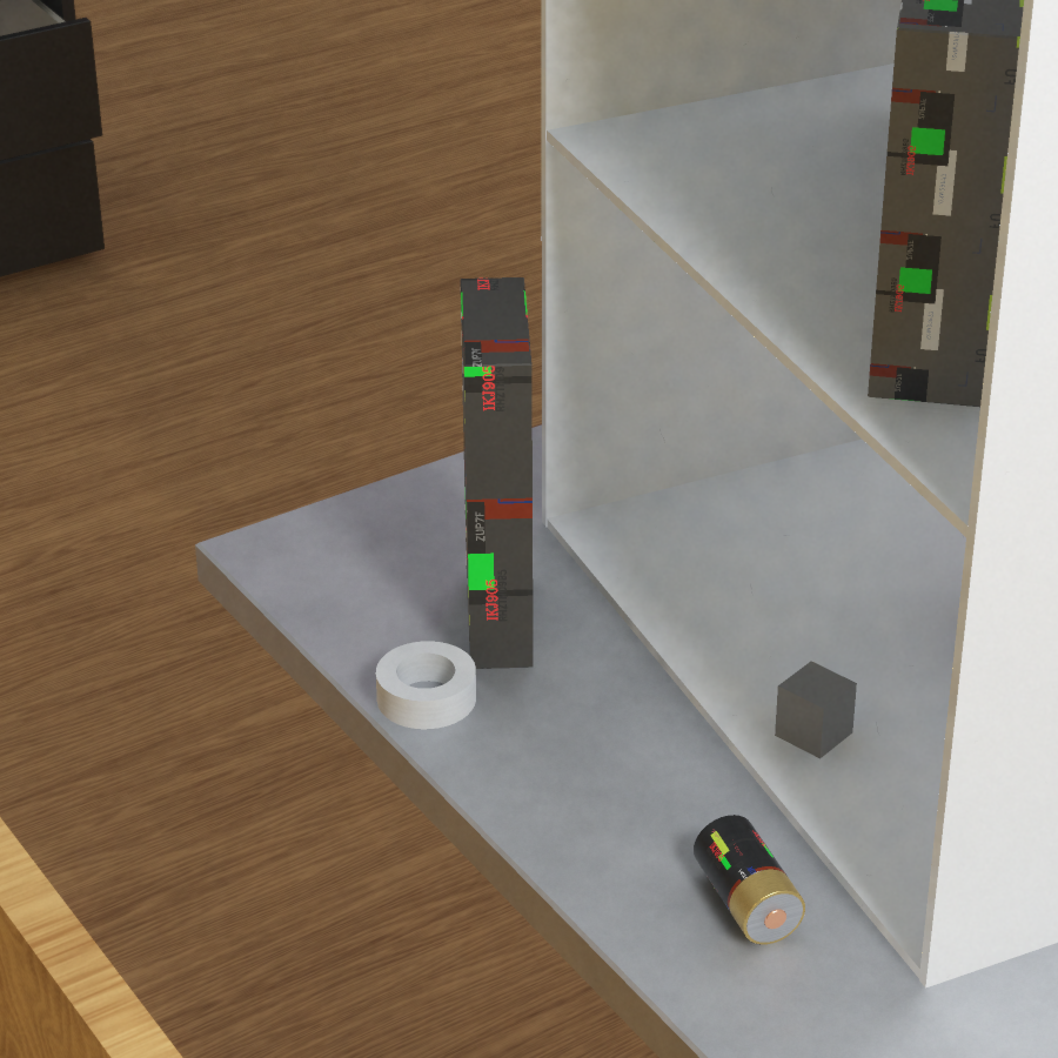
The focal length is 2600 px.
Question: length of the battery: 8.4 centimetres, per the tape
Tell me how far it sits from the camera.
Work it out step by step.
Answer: True span ≈ 8.4 cm (as stated)
Opposite edges: (711, 823), (786, 935)
Span in the image = sqrt((786 - 711)^2 + (935 - 823)^2) = 135 px
Distance from the camera = focal length * true span / span in the image = 2600 * 8.4 / 135 = 161.8 cm
